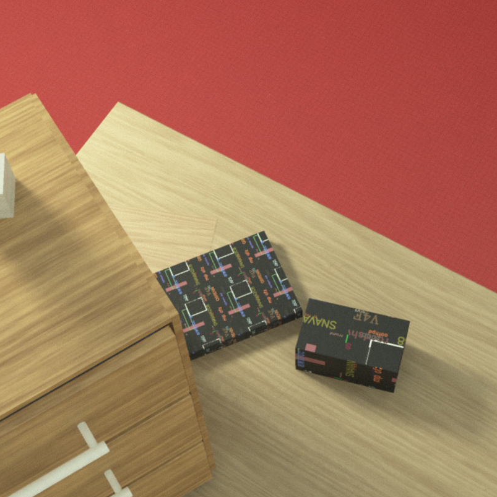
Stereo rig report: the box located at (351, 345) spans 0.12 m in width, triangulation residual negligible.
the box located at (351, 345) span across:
0.12 m
